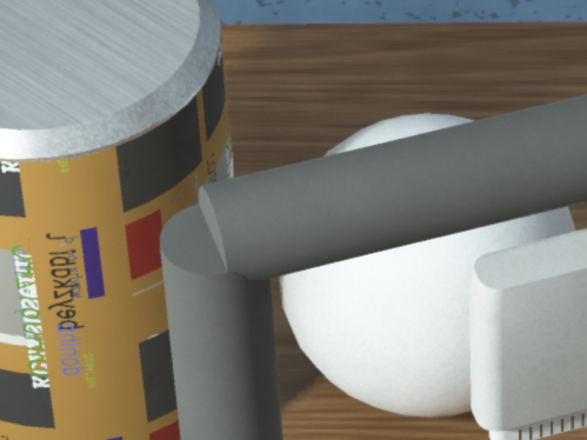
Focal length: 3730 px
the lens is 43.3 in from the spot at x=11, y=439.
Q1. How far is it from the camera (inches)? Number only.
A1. 43.3

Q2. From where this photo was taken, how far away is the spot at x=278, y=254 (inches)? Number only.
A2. 34.1

